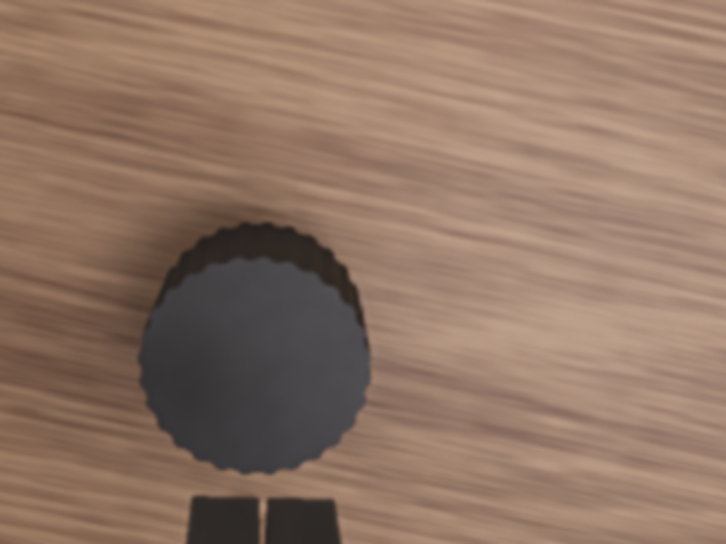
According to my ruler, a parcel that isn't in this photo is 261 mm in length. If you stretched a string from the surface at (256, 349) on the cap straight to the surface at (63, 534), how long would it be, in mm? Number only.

53

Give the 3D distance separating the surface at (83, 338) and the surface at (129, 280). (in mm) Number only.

12

